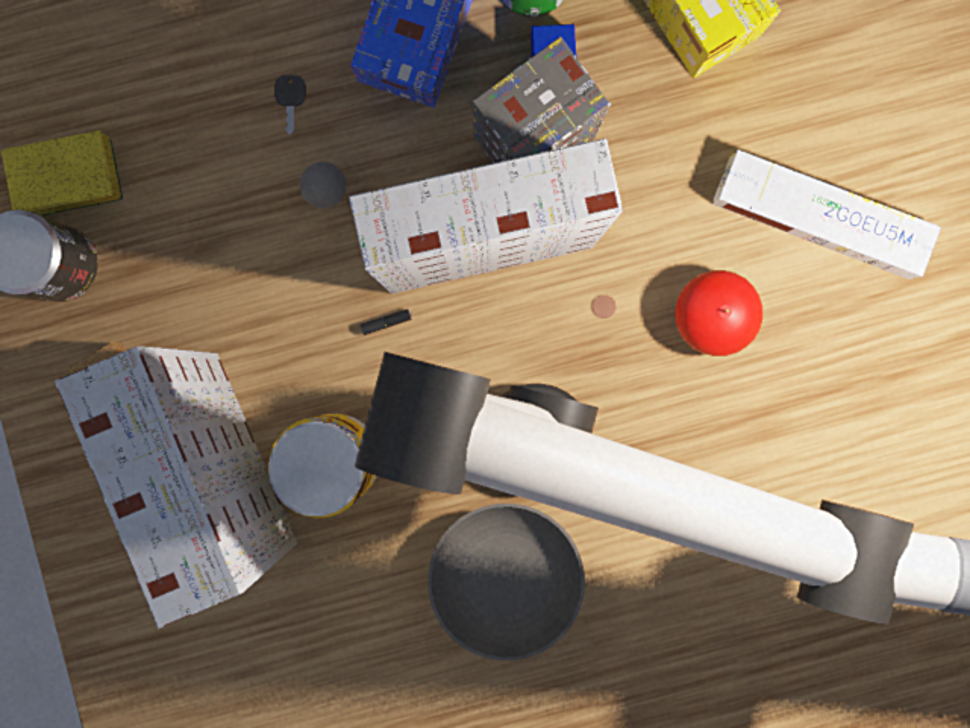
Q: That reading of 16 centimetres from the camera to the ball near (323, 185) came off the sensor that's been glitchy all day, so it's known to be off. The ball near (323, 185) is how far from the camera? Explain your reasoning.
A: True span ≈ 3.8 cm
Edges: (306, 169), (339, 201)
Span in pixels = √((339 - 306)² + (201 - 169)²) = 46 px
Focal length ≈ 1470 px
Distance = focal length × true span / span in pixels = 1470 × 3.8 / 46 = 121.4 cm
